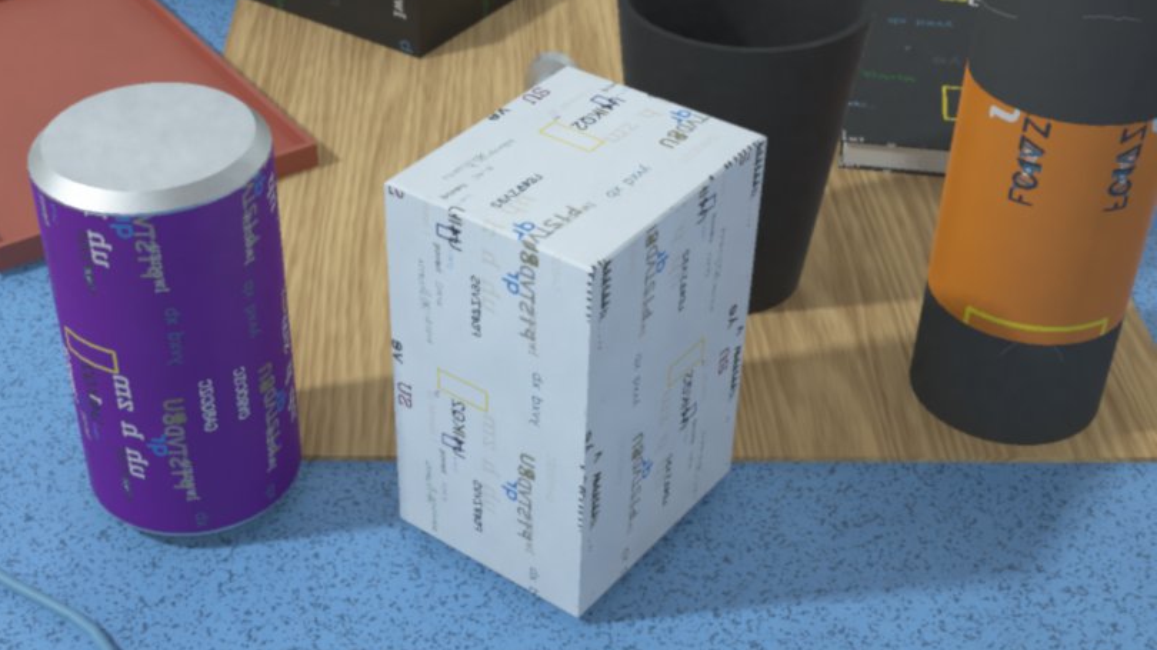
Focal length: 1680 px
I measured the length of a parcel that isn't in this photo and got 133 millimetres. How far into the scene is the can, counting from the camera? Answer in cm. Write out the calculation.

Physical size ≈ 13.3 cm
Endpoints: (136, 84), (222, 530)
Size in the image = √((222 − 136)² + (530 − 84)²) = 454 px
Distance = focal length × physical size ÷ size in the image = 1680 × 13.3 ÷ 454 = 49.2 cm
